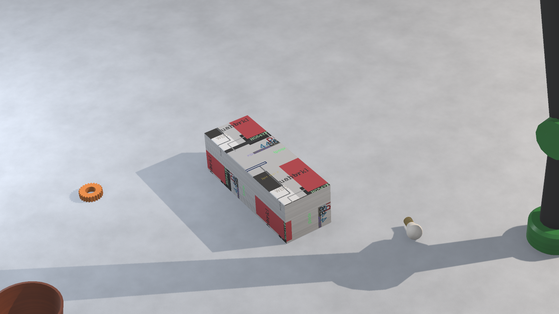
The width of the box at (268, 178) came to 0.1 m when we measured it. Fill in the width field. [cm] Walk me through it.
Real size ~ 10.0 cm, as given
No estimate is needed, so the answer is 10.0 cm.
